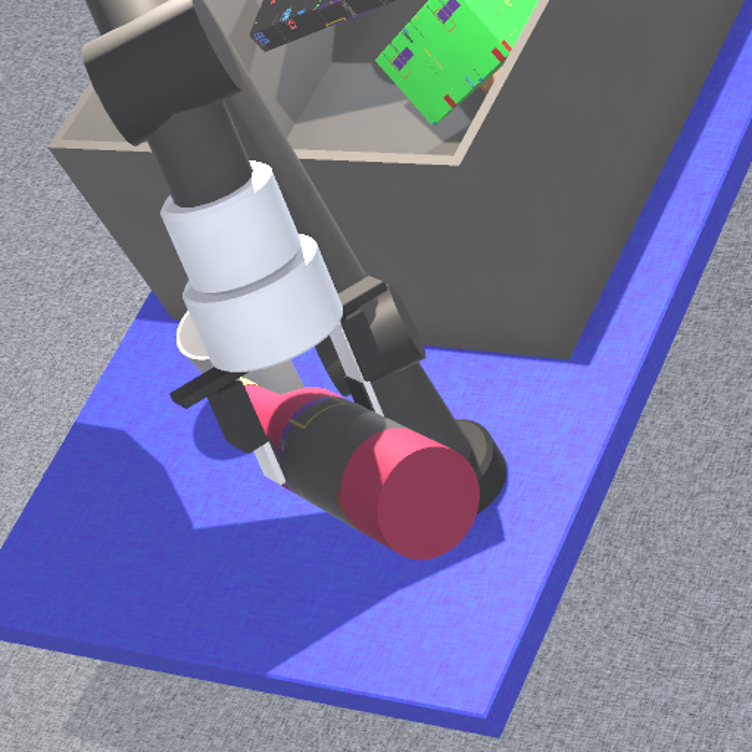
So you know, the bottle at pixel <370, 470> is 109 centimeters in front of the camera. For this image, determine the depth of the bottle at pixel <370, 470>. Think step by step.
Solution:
Depth ≈ 109.0 cm (as stated)
There's nothing to calculate: the depth is 109.0 cm.
